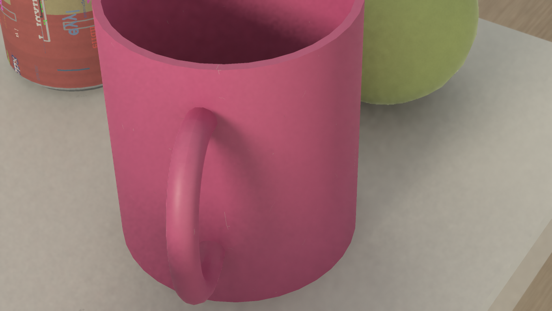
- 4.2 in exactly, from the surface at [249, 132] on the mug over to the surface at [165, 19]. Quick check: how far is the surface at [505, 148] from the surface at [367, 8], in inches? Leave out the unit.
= 4.1
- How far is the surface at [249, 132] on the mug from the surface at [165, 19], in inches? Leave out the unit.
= 4.2
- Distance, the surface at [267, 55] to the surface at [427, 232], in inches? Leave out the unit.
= 4.5
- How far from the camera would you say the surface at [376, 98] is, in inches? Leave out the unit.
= 24.1
